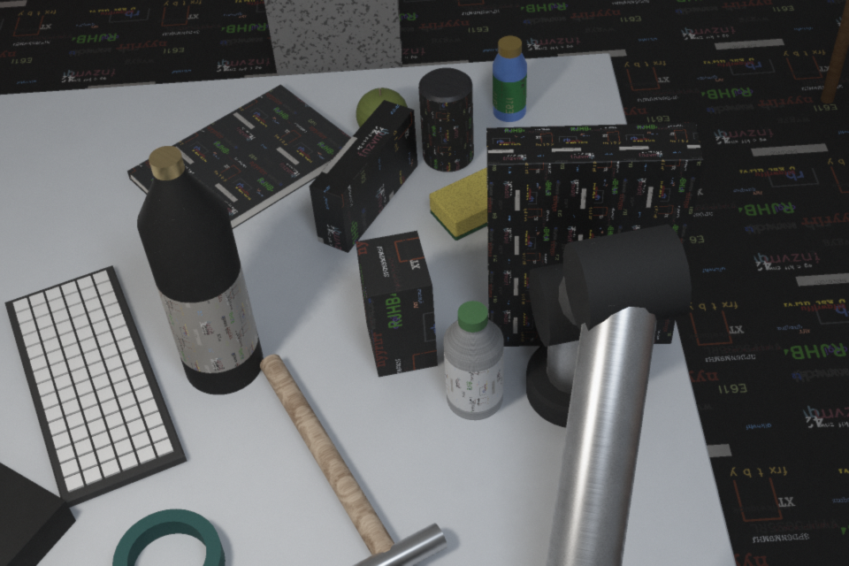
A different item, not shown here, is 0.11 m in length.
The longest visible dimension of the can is 0.132 m.
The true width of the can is 0.063 m.
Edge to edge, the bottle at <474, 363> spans 0.058 m.
